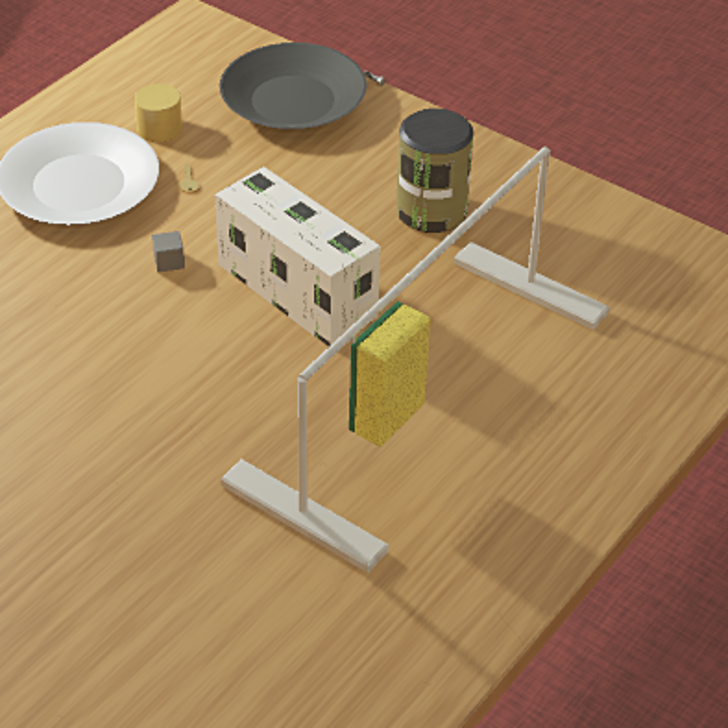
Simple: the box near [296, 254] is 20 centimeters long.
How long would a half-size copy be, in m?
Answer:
0.1 m
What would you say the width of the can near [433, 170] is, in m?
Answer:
approximately 0.08 m
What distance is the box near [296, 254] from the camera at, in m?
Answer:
approximately 1.74 m
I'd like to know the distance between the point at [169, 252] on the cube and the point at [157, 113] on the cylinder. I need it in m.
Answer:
approximately 0.23 m
